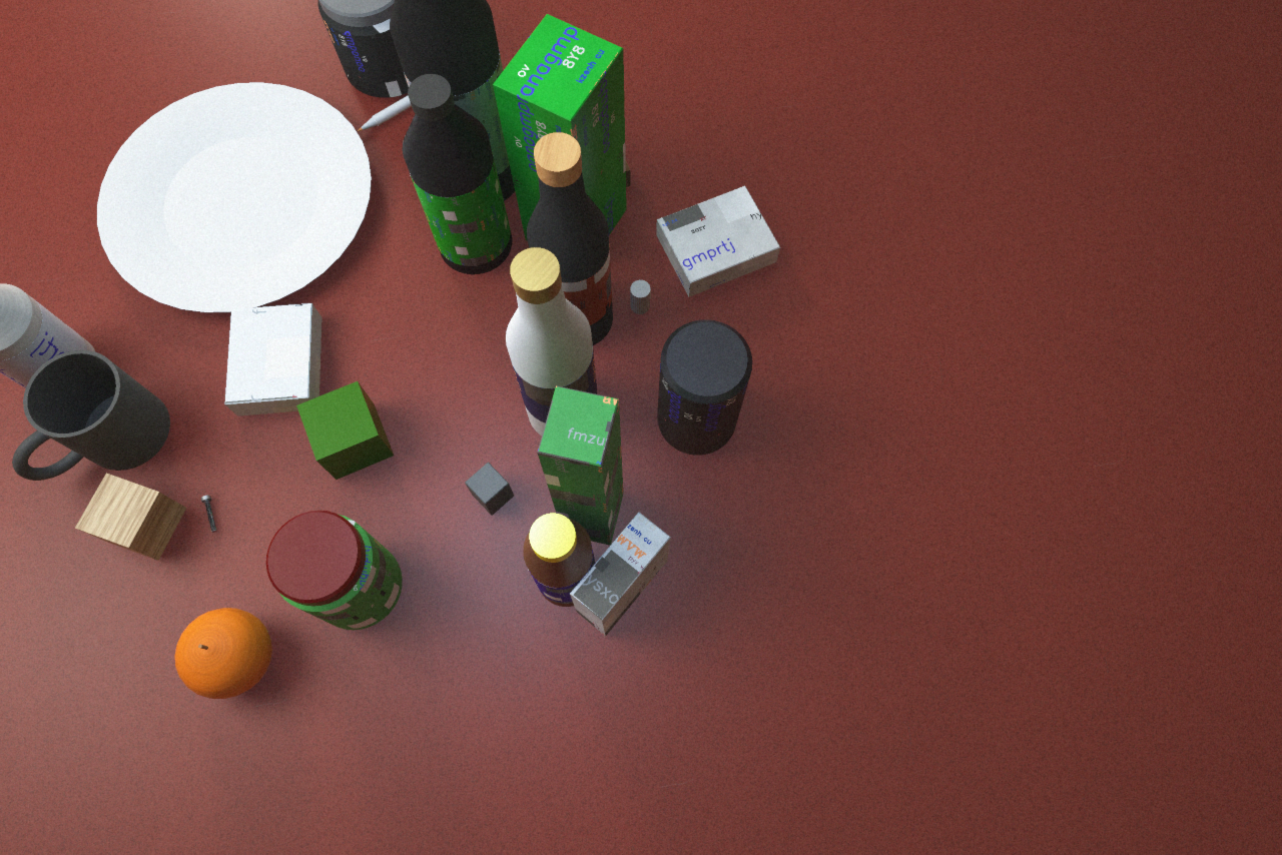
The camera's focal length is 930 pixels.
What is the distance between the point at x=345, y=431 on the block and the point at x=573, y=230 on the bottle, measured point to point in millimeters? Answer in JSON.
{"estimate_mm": 241}
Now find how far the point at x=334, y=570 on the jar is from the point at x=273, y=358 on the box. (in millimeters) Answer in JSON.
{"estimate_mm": 232}
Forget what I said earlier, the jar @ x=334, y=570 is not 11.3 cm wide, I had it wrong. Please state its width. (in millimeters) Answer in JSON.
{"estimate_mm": 68}
